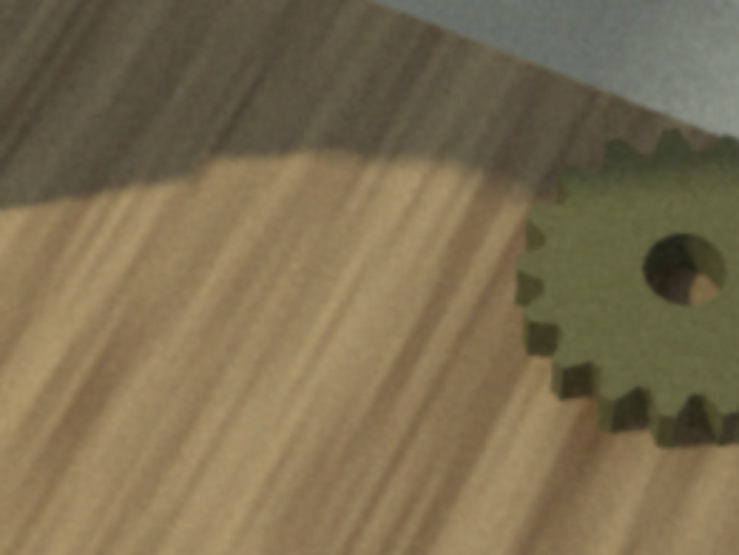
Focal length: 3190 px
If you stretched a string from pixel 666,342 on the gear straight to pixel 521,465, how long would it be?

33 mm

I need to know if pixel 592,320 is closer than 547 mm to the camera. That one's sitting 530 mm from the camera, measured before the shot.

yep

